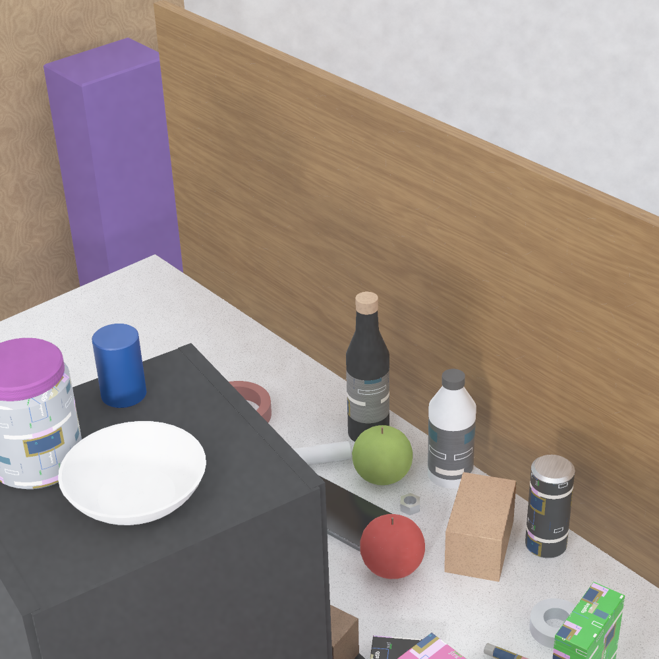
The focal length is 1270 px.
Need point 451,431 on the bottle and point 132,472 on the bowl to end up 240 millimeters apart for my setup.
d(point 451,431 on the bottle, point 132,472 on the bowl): 609 millimeters
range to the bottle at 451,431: 1673 millimeters
